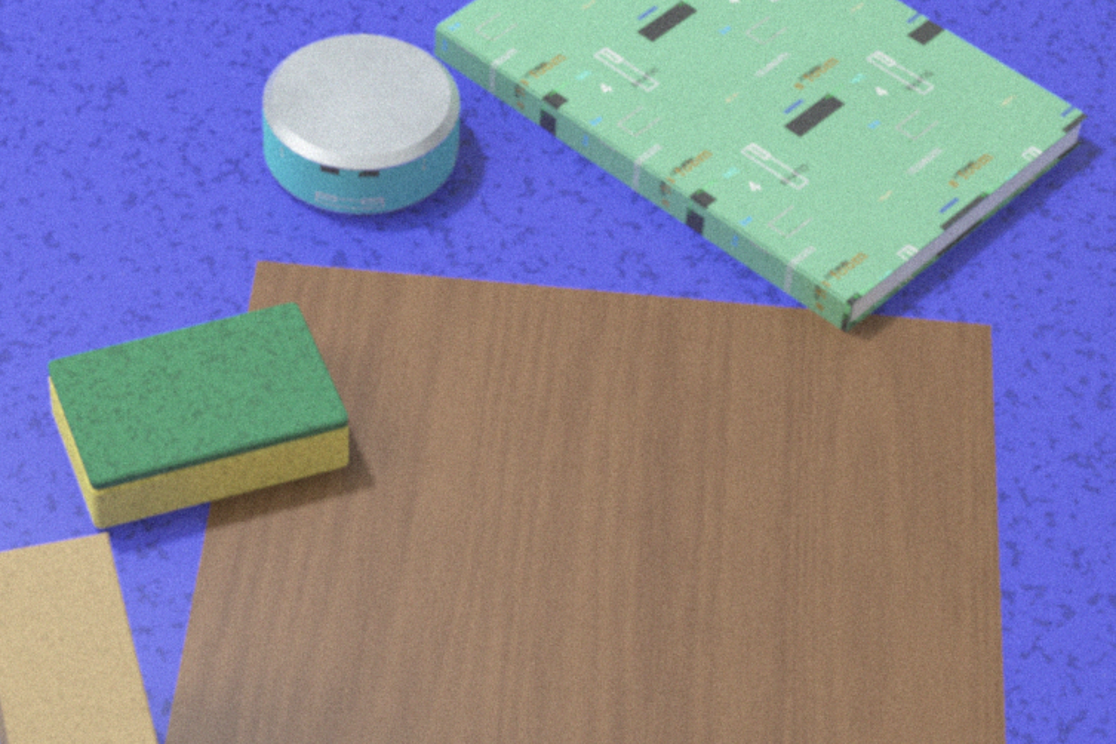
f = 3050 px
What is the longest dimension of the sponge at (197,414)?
108mm
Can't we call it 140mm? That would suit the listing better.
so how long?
108mm
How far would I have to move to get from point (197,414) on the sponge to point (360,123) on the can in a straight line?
174mm
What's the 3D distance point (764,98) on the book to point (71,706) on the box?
480mm
